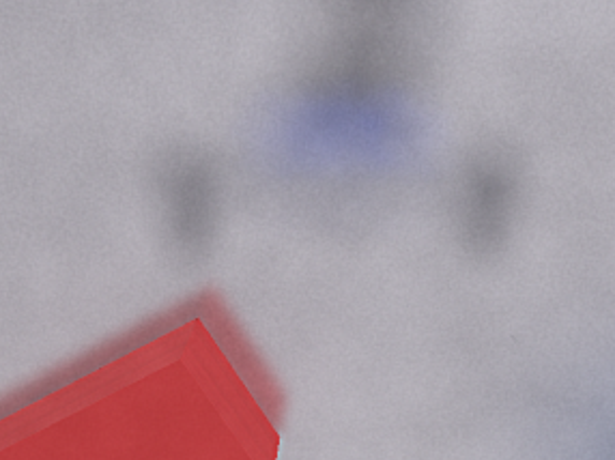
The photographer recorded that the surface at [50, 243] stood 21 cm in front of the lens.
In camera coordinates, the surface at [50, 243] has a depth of 21 cm.
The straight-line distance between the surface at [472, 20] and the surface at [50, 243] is 10.7 cm.
